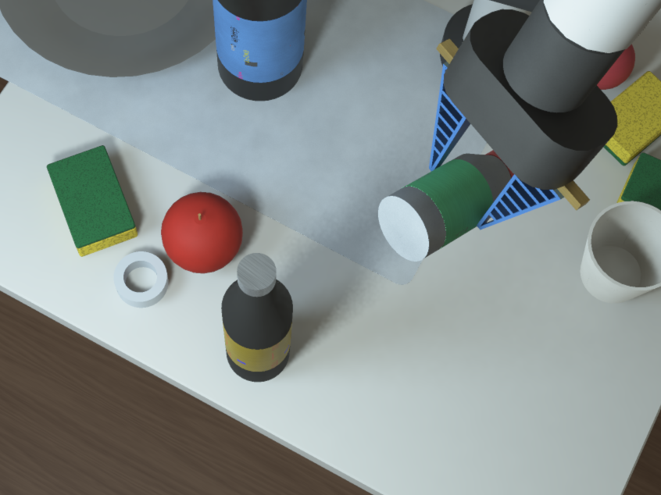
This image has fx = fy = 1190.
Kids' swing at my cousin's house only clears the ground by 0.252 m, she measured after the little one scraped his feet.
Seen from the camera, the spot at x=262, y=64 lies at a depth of 1.138 m.
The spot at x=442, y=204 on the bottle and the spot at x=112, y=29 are 0.605 m apart.
